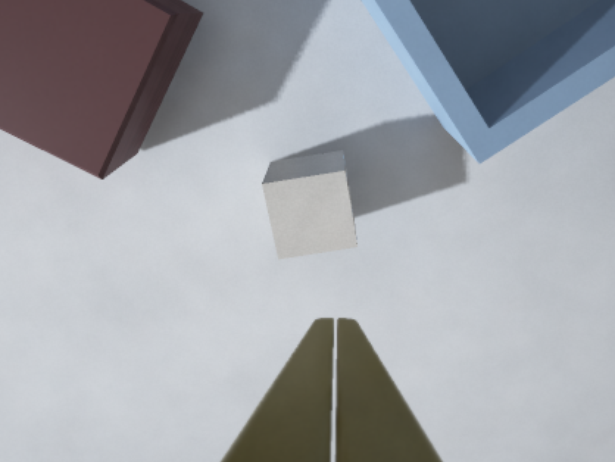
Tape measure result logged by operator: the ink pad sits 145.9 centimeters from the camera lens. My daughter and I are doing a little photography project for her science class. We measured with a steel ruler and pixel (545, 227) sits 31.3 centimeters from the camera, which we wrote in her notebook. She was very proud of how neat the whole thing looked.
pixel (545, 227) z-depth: 31.3 centimeters
